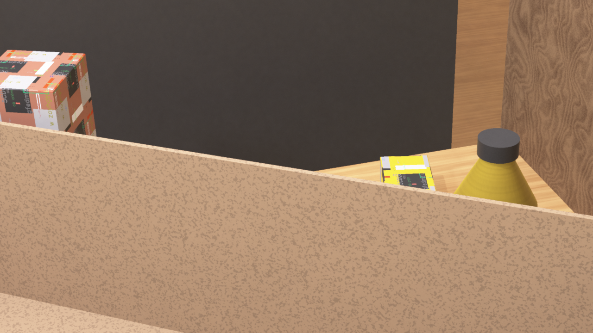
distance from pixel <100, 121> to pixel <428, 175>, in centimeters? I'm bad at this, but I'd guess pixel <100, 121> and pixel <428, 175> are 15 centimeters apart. Roughly 39.9 cm.
